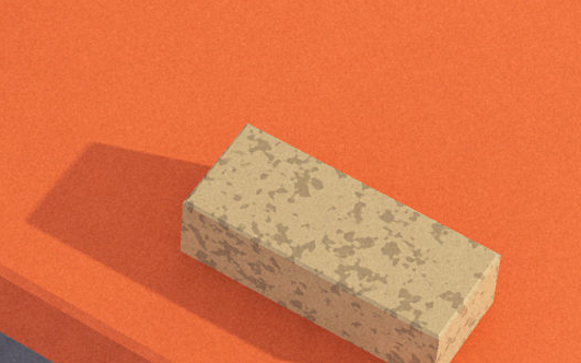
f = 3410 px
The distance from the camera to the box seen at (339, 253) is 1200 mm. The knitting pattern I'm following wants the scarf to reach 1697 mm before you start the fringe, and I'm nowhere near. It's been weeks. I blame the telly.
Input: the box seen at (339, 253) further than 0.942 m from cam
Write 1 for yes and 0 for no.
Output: 1
